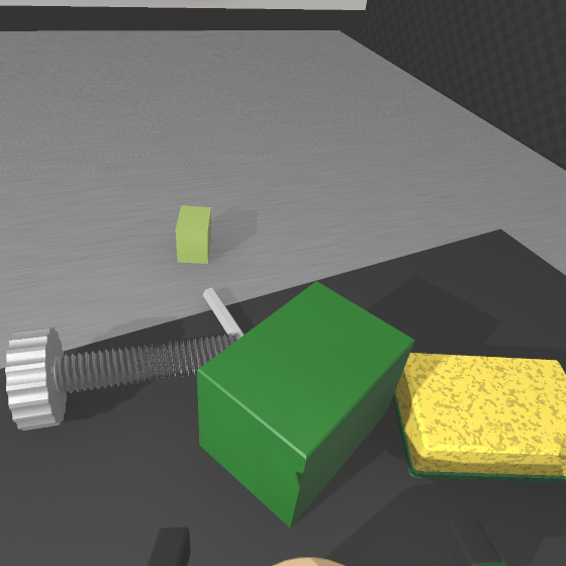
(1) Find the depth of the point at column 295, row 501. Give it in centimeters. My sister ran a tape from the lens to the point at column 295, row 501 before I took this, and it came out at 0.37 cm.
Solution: It looks closer to 20.2 cm, so I'd double-check that 0.37 cm.
